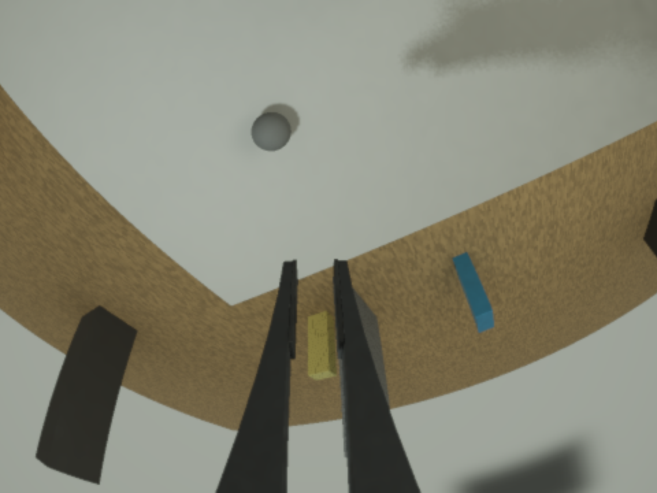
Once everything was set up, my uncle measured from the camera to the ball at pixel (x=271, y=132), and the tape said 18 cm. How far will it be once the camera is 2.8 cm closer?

Going by the figure you gave, it's 15.2 cm.

